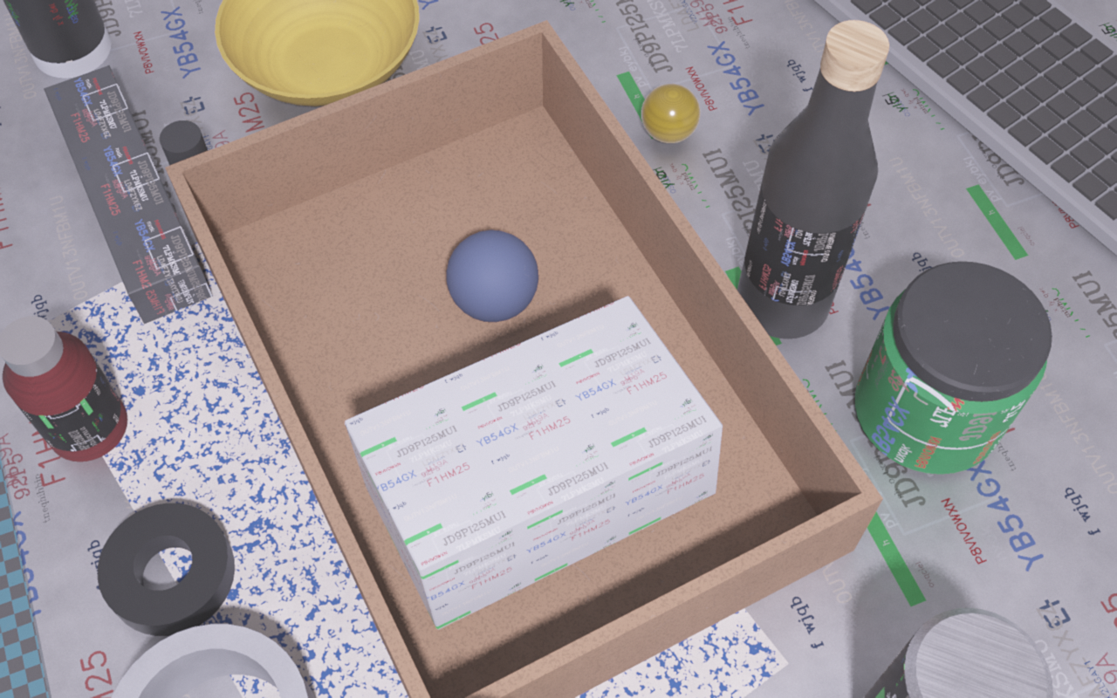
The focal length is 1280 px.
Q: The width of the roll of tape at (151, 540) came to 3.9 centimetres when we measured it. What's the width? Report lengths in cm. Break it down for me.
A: Physical span = 3.9 cm, as given
So the width is 3.9 cm.
